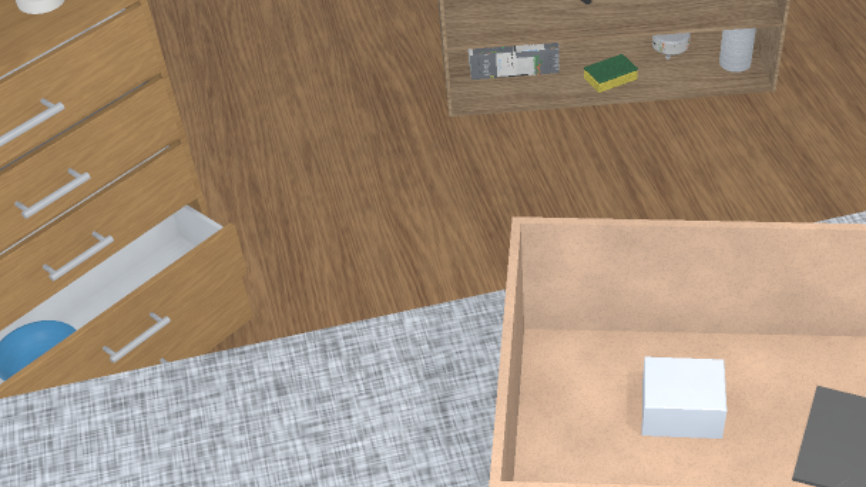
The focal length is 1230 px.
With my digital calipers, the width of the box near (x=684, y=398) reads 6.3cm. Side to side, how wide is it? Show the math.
Real span = 6.3 cm (from the question)
There's nothing to calculate: the width is 6.3 cm.
